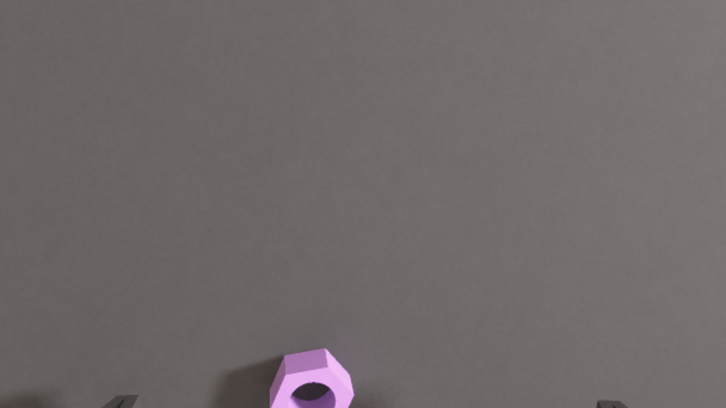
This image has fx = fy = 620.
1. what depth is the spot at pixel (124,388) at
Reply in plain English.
The scene depth at the spot at pixel (124,388) is 11 centimeters.
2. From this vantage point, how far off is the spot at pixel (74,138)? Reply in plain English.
The distance from the camera to the spot at pixel (74,138) is 9.7 centimeters.
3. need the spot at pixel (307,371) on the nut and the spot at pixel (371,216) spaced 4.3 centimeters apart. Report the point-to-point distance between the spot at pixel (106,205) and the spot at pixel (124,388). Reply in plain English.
The vector from the spot at pixel (106,205) to the spot at pixel (124,388) has a length of 3.4 centimeters.
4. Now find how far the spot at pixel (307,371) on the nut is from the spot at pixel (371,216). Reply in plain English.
The distance from the spot at pixel (307,371) on the nut to the spot at pixel (371,216) is 2.9 centimeters.
